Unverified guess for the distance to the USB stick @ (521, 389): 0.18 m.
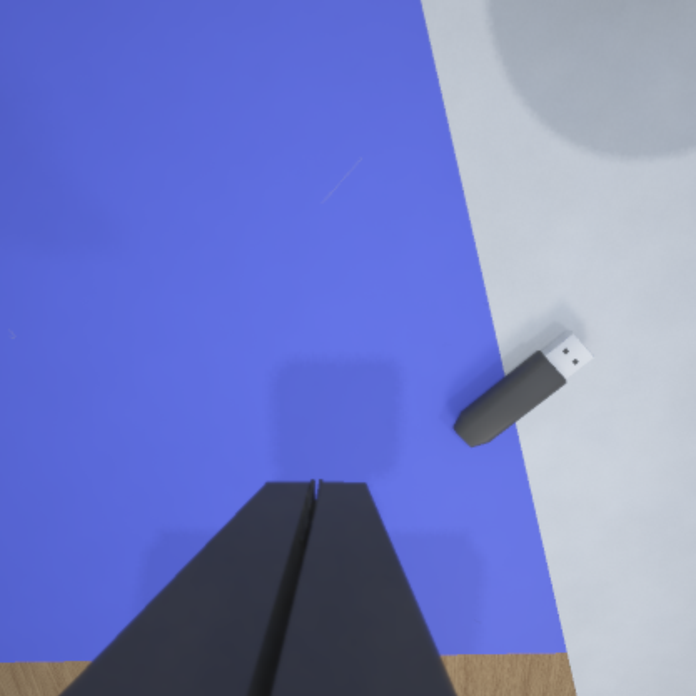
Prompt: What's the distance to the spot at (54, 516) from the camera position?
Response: 0.221 m.

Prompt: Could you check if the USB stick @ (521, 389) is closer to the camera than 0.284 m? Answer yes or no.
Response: Yes.

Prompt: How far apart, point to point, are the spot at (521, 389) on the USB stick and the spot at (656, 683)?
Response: 0.176 m.

